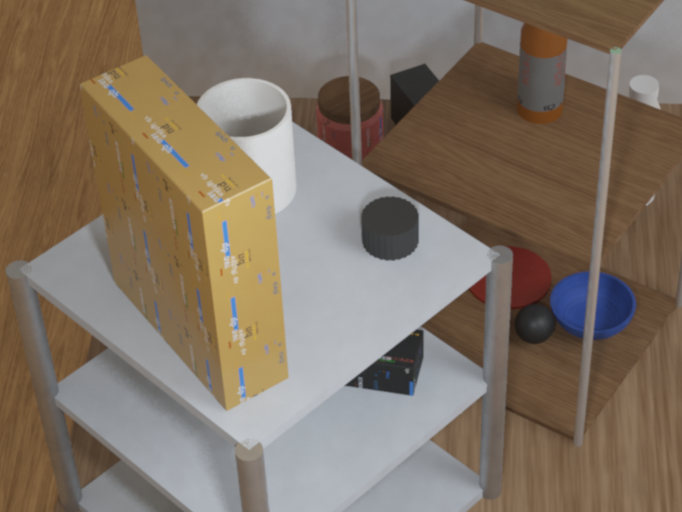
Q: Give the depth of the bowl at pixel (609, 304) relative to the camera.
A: About 1.8 meters
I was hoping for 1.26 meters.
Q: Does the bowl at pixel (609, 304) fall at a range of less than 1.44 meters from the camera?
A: No
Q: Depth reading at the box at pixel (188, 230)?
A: About 1.22 meters
